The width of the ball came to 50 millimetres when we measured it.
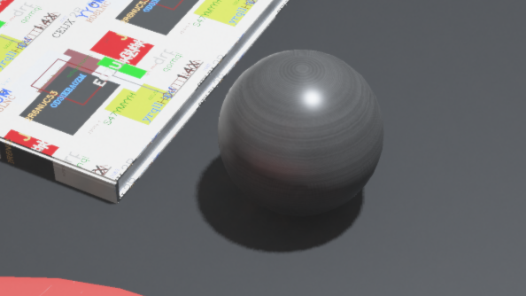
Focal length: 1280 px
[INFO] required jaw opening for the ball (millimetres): 50
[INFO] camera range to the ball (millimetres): 375
